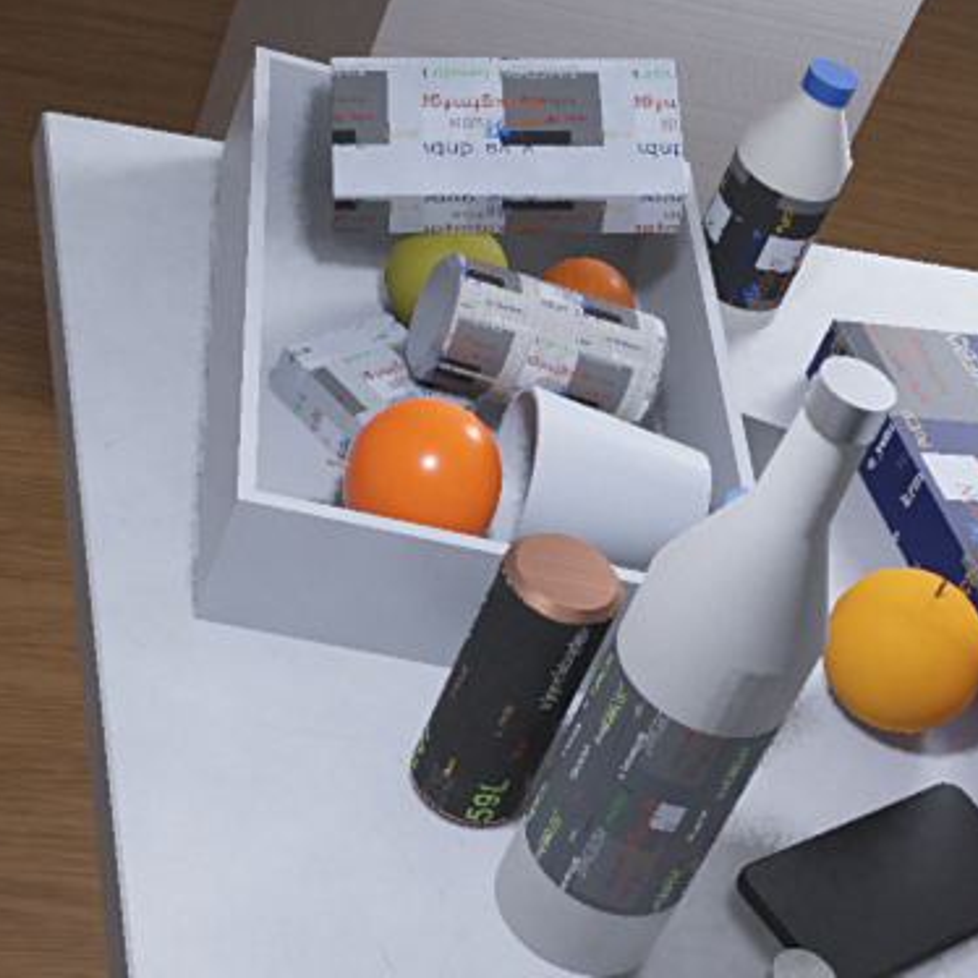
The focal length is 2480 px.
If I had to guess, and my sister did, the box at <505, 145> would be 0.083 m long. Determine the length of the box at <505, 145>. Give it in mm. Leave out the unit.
183
